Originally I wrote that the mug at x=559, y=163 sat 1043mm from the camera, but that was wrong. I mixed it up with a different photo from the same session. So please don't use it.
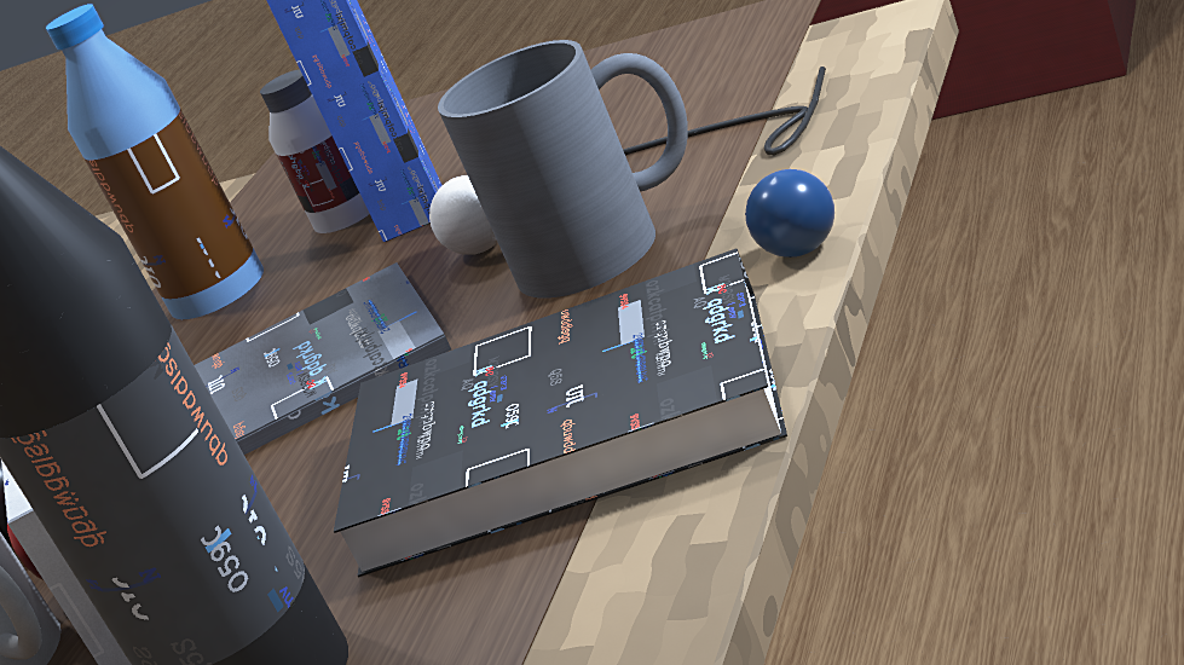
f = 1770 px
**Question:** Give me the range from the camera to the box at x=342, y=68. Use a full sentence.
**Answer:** The range from the camera to the box at x=342, y=68 is 992mm.

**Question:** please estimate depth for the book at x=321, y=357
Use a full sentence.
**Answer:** In camera coordinates, the book at x=321, y=357 has a depth of 917mm.

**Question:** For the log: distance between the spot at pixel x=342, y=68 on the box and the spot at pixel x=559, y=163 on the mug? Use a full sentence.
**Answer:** Measured in 3D, the distance from the spot at pixel x=342, y=68 on the box to the spot at pixel x=559, y=163 on the mug is 198mm.

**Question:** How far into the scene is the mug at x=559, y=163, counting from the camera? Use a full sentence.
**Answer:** The camera sees the mug at x=559, y=163 at a depth of 844mm.

